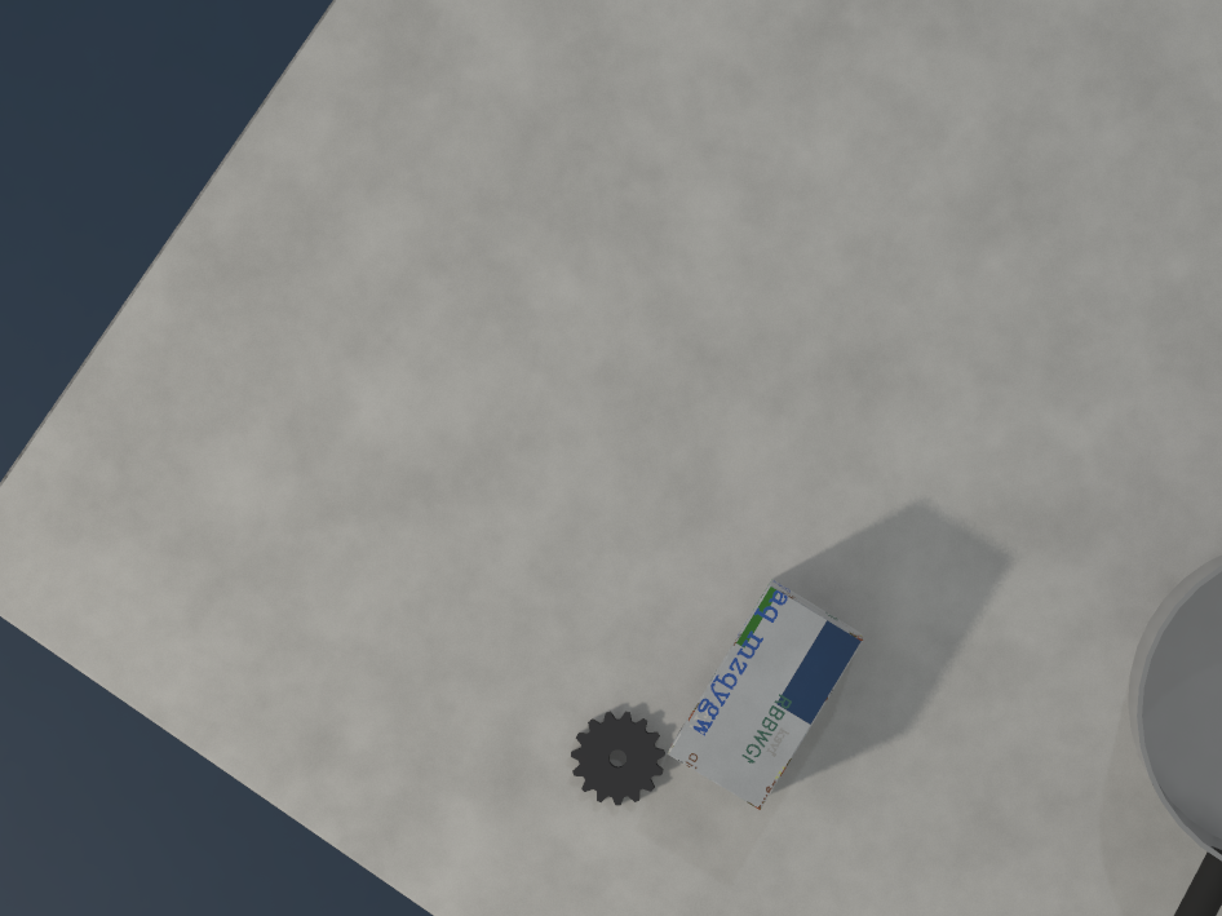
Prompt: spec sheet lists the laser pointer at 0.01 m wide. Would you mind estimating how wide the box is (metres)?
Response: 0.06 m

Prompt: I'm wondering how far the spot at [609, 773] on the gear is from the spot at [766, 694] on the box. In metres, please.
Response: 0.13 m

